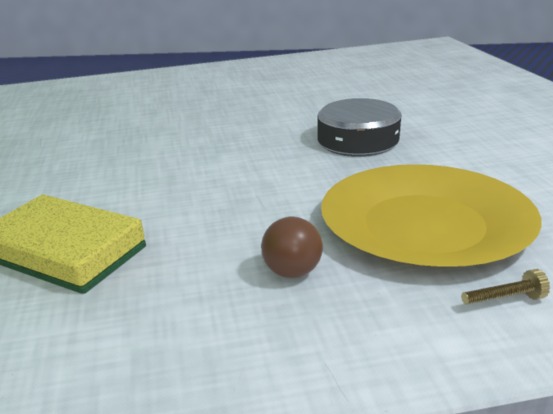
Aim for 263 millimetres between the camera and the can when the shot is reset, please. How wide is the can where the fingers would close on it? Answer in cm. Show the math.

Depth ≈ 56.4 cm
Opposite edges: (317, 127), (399, 127)
Apparent size = 399 - 317 = 82 px
Focal length ≈ 560 px
Real size = depth · apparent size / focal length = 56.4 · 82 / 560 = 8.3 cm
